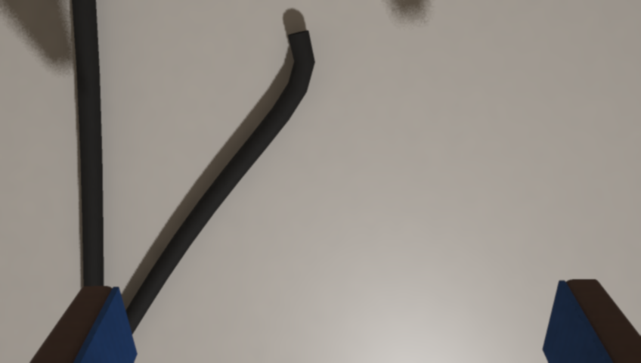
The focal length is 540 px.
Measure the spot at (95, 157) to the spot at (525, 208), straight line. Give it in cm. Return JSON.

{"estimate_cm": 15}

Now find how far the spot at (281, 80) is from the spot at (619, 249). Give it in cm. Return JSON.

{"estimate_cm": 14}

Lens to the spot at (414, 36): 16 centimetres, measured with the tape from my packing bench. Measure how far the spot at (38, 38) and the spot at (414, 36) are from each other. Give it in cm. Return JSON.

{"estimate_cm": 11}

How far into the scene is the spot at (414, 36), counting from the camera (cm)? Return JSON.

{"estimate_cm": 16}

